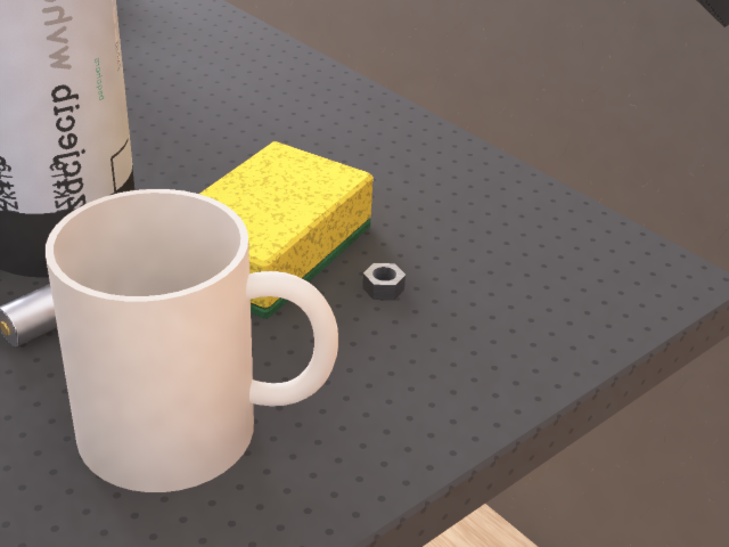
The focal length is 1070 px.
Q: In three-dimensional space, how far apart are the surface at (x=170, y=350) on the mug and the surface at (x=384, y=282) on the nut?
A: It comes to 0.175 m.
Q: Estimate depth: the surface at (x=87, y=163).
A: Maybe 0.535 m.
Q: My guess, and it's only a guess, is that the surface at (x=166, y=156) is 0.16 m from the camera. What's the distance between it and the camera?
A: Its depth is about 0.669 m.
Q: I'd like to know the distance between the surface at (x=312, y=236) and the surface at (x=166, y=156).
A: The distance is about 0.162 m.
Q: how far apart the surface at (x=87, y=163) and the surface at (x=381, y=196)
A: Around 0.183 m.
